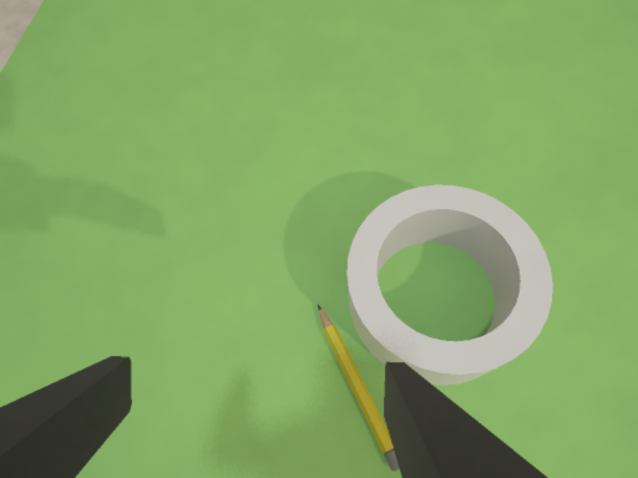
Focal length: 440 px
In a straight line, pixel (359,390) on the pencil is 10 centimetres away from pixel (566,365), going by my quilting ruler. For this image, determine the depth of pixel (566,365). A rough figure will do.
21 centimetres.
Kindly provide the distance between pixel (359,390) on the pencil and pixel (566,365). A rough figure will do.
I get 10 centimetres.
